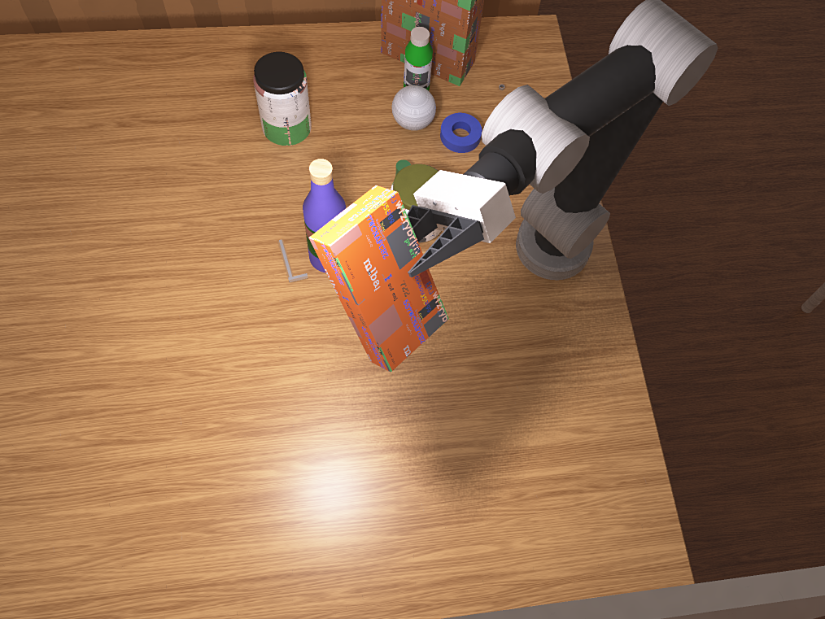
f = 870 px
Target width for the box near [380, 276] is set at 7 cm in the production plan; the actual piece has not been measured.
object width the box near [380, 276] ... 9.4 cm.
